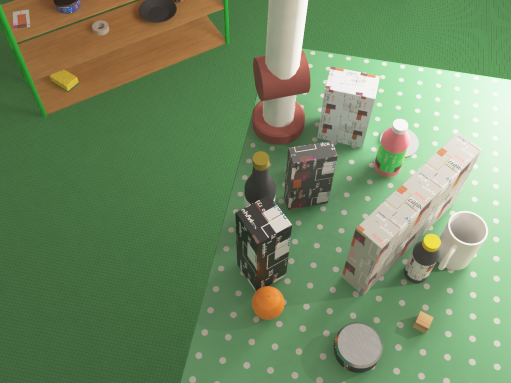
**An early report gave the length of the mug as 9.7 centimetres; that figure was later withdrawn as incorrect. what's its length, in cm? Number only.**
12.2

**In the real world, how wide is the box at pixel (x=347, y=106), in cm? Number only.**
10.2

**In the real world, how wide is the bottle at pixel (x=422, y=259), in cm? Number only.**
4.4

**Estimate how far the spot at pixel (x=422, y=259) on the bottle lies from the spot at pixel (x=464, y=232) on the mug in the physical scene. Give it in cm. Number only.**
15.2

